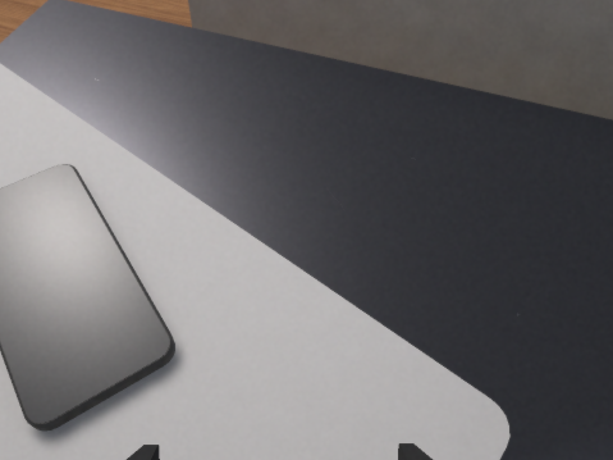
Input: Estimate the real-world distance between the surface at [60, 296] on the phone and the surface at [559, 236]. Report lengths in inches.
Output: approx. 11.6 inches
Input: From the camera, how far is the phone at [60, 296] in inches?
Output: approx. 11 inches
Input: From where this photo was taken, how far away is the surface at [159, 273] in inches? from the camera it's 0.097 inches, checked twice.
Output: Roughly 11.8 inches. The 0.097 inches figure must have the wrong number or unit.
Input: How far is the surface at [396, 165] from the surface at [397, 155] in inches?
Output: approx. 0.4 inches
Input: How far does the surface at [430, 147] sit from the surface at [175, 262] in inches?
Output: approx. 7.5 inches
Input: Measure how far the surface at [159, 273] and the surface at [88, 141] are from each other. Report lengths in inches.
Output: approx. 4.9 inches
